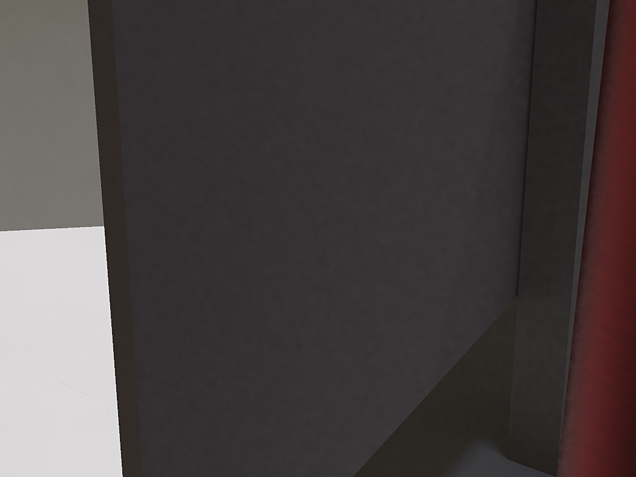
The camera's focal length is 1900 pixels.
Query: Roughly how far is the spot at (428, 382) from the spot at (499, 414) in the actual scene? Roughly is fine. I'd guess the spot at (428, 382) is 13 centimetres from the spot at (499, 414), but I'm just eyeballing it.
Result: Approx. 15 centimetres.
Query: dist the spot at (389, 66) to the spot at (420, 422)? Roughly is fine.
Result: Approx. 29 centimetres.
